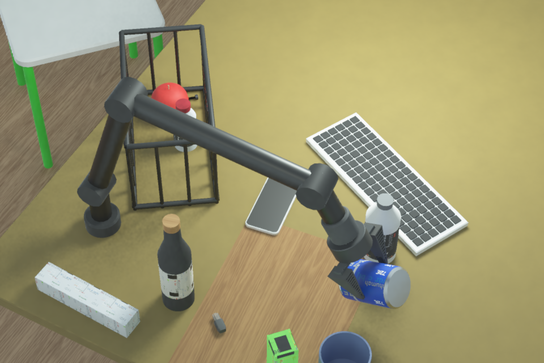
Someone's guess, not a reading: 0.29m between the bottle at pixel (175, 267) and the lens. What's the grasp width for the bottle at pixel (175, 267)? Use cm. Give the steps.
Depth ≈ 209.1 cm
Edge pixels: (158, 264), (191, 261)
Apparent span = √((191 - 158)² + (264 - 261)²) = 33 px
Focal length ≈ 1190 px
True span = depth · apparent span / focal length = 209.1 · 33 / 1190 = 5.8 cm
